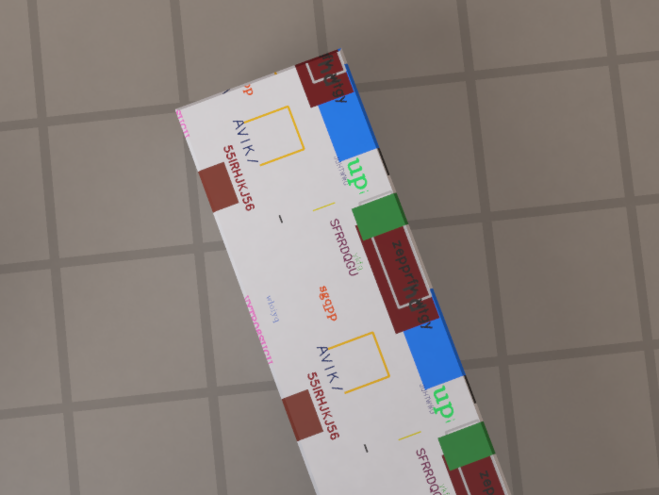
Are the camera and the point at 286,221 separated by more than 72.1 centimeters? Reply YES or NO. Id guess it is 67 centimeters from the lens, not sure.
NO

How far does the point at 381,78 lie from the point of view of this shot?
Approx. 59.9 centimeters

